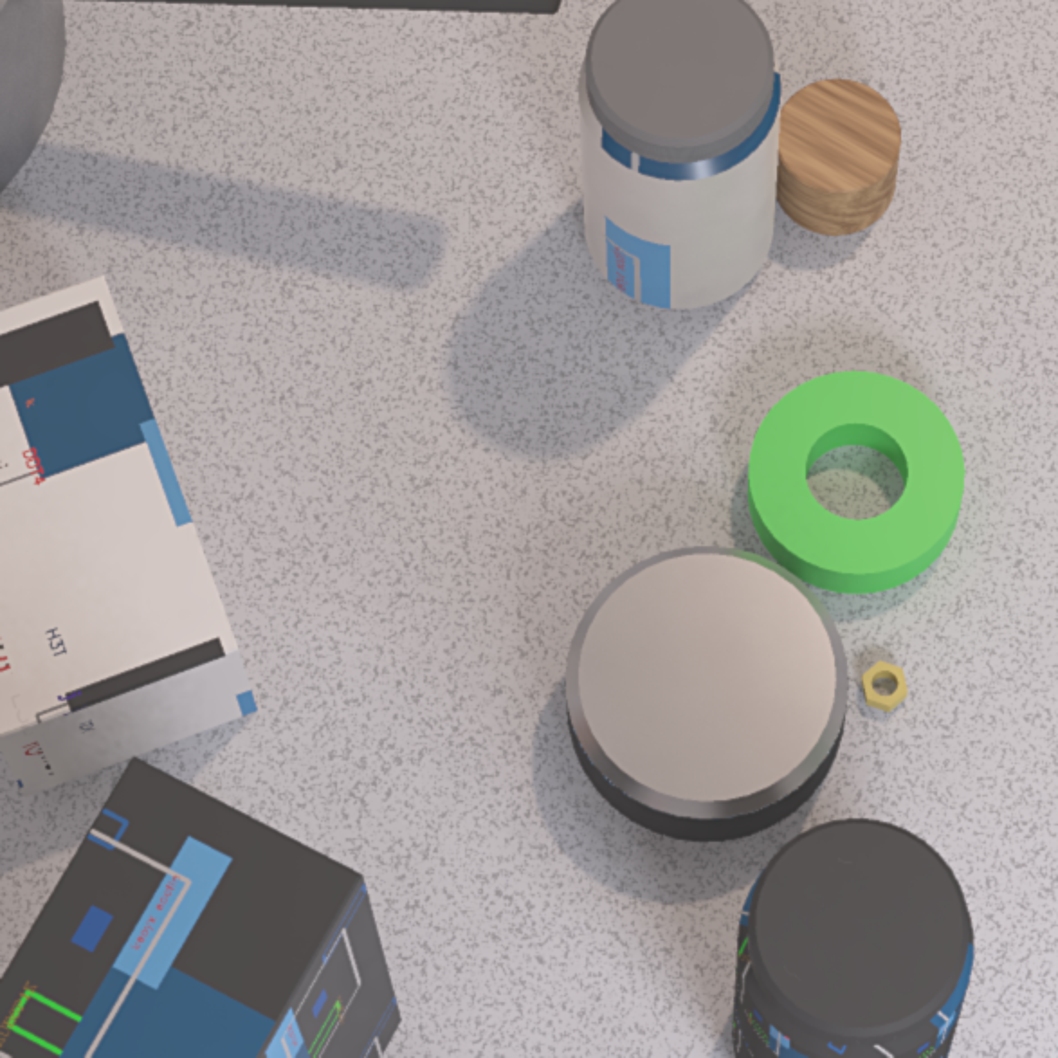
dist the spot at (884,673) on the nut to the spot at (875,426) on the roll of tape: 7.7 cm
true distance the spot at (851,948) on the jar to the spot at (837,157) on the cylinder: 29.4 cm
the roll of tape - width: 6.6 cm
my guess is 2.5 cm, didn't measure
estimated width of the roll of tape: 6.6 cm
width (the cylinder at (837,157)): 3.8 cm
